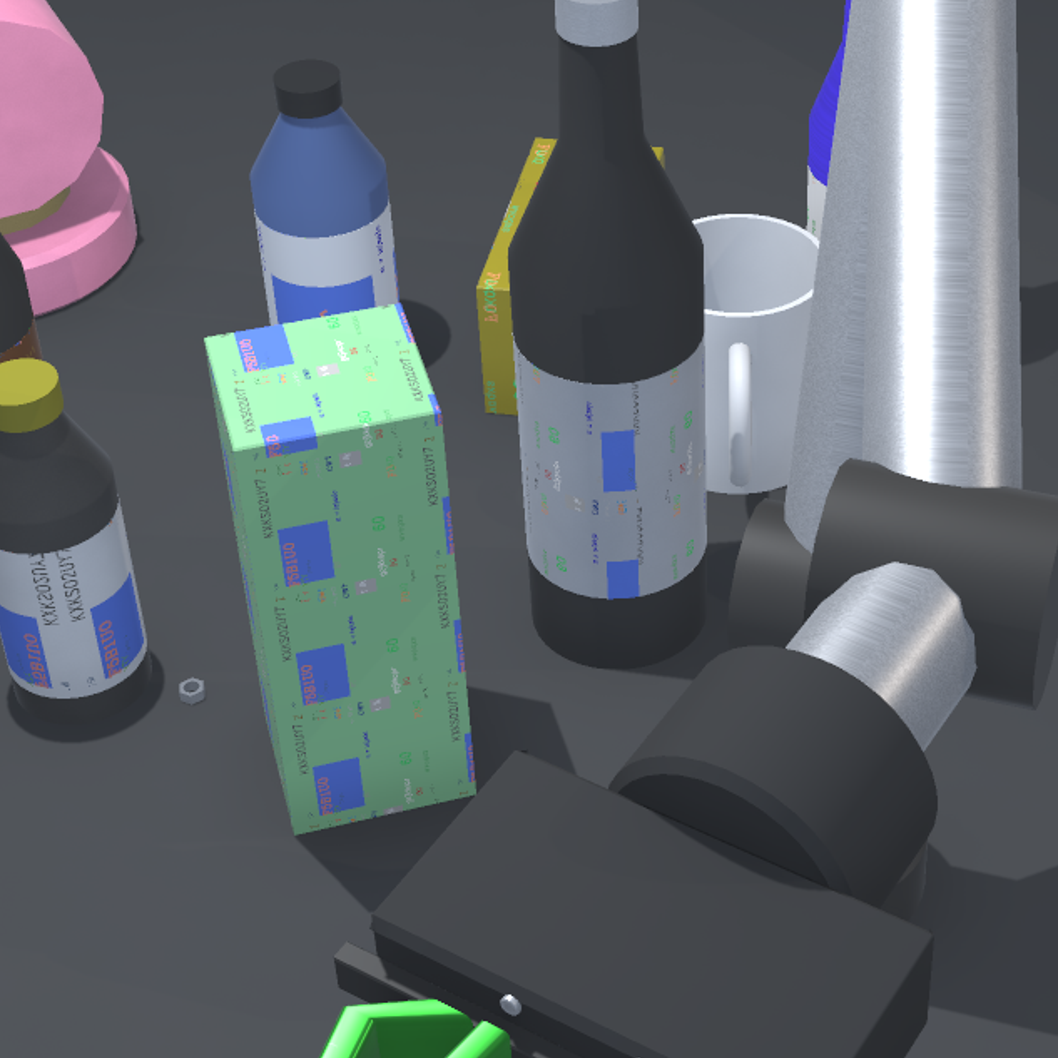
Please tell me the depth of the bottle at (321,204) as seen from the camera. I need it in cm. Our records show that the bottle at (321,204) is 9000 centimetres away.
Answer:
About 113 centimetres, going by the photo. Is 9000 centimetres a typo?
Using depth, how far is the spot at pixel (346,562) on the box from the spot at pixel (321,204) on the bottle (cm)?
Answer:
About 27 centimetres apart.
